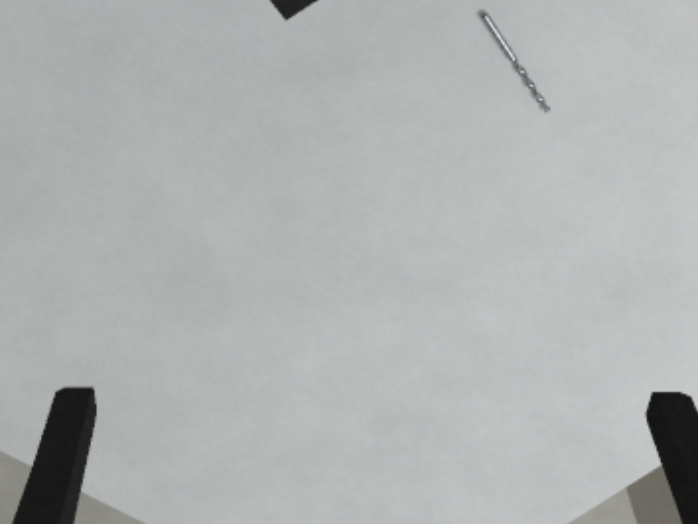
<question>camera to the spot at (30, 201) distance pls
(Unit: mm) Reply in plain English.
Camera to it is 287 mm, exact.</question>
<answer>You said it's 287 mm.</answer>
